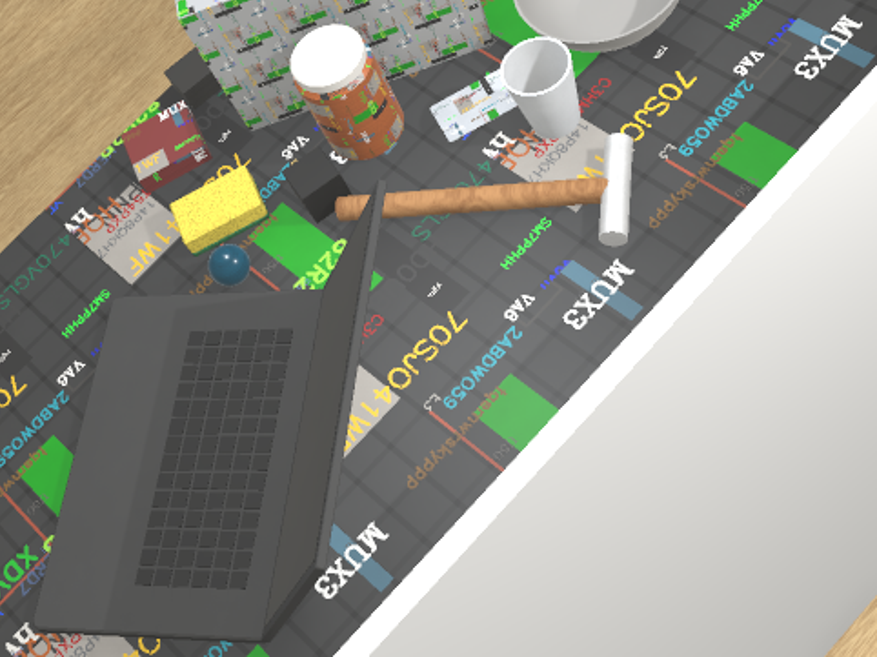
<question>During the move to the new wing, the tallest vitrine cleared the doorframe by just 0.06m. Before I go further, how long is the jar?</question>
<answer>0.14m</answer>
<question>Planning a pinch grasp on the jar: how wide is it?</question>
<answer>0.08m</answer>
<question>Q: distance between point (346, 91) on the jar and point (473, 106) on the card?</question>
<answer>0.15m</answer>
